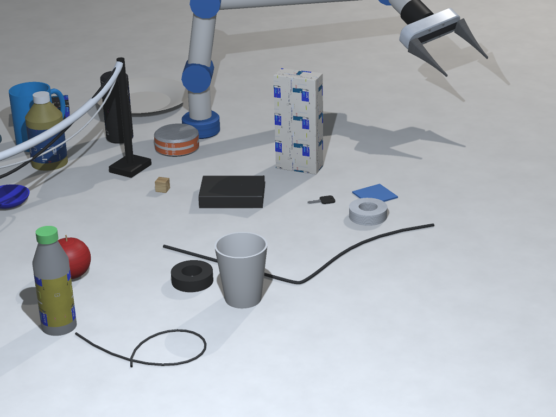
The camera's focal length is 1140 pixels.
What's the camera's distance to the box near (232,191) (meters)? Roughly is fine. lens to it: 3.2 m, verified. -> 3.2 m
